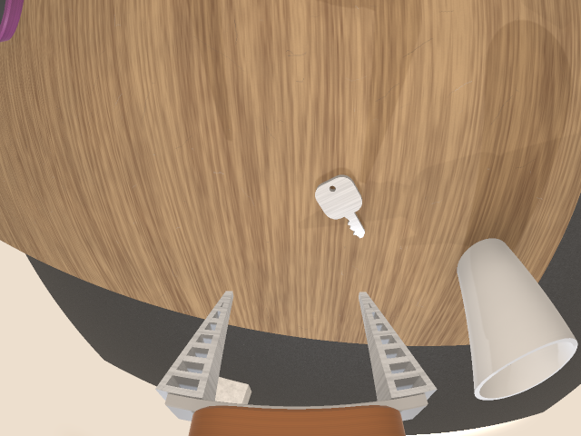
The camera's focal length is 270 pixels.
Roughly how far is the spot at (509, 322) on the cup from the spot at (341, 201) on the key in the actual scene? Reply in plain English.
Straight-line distance, the spot at (509, 322) on the cup to the spot at (341, 201) on the key: 4.8 inches.
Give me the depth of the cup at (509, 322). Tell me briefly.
The scene depth at the cup at (509, 322) is 3.8 inches.
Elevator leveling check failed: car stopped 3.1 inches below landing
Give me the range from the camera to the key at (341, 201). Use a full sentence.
The camera sees the key at (341, 201) at a depth of 6.4 inches.
